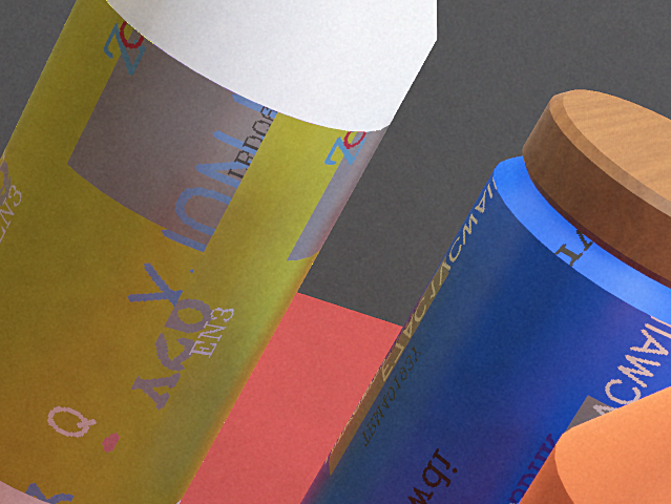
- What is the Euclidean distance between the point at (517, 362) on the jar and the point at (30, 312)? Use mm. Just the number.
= 97
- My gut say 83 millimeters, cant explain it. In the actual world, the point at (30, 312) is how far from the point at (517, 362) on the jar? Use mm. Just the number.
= 97
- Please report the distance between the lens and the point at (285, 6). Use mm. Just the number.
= 400
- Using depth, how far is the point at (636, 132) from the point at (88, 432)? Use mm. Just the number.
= 126
